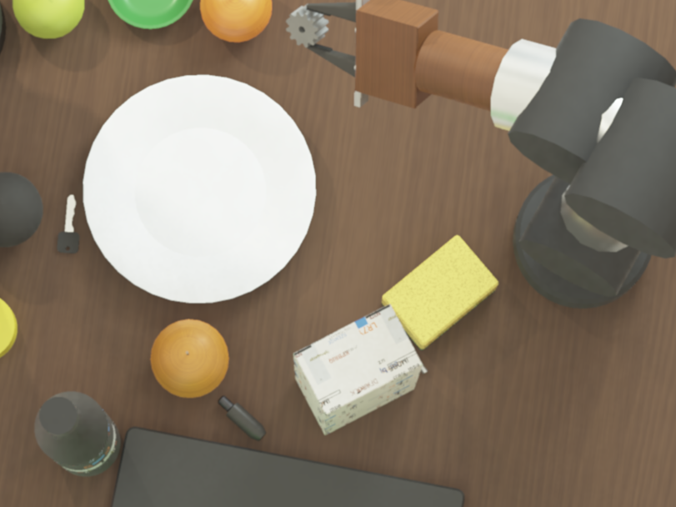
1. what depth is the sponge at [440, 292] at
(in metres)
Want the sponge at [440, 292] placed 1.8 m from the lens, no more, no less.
approx. 2 m
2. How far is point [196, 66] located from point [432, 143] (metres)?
approx. 0.2 m
